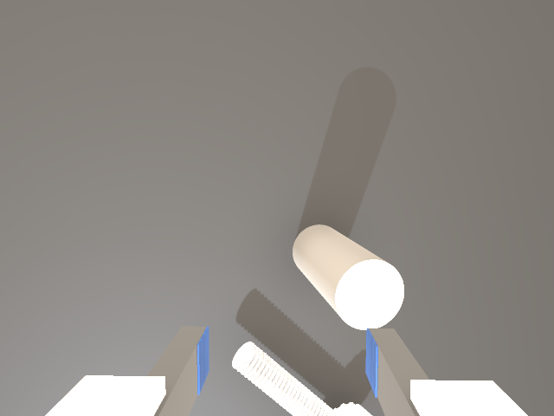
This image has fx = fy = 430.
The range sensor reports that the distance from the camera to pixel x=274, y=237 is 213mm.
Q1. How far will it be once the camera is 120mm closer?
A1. It works out to 93mm.

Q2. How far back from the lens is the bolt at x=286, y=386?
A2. The bolt at x=286, y=386 is at a depth of 202mm.

